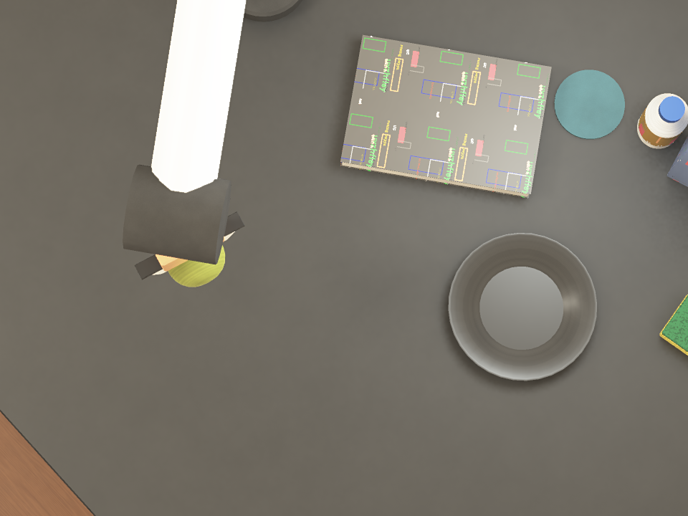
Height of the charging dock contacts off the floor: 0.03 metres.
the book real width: 0.17 metres
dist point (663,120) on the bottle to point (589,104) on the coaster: 0.13 metres
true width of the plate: 0.18 metres
